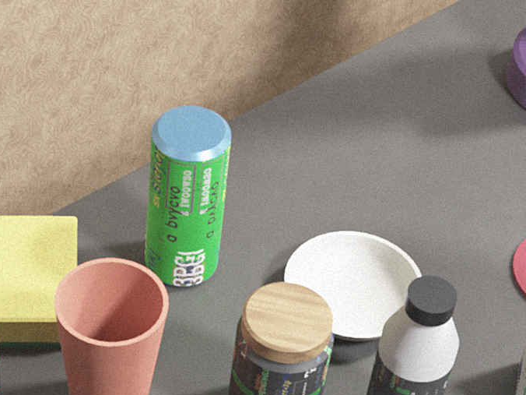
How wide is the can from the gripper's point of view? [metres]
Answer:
Maybe 0.052 m.
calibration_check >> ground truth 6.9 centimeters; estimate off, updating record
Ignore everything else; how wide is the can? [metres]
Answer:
0.069 m
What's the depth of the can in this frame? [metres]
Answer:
1.353 m.
